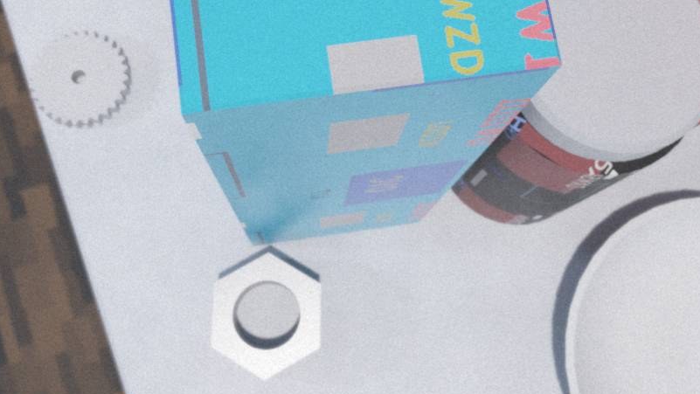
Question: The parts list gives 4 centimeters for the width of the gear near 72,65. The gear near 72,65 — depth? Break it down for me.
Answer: Physical size = 4.0 cm, as given
Edges: (45, 114), (115, 45)
Size in the image = √((115 − 45)² + (114 − 45)²) = 98 px
Focal length ≈ 900 px
Depth = focal length × physical size / size in the image = 900 × 4.0 / 98 = 36.7 cm
